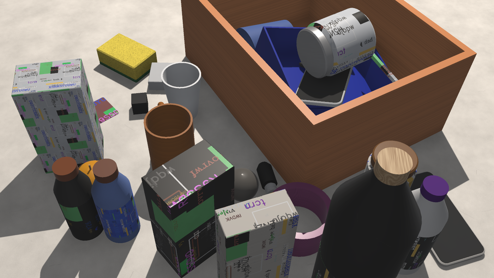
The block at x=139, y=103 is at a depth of 34.6 in.
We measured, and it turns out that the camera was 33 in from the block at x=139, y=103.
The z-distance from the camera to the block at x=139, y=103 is 33 in.
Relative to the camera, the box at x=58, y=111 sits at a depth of 26.8 in.
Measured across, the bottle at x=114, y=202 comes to 1.9 in.
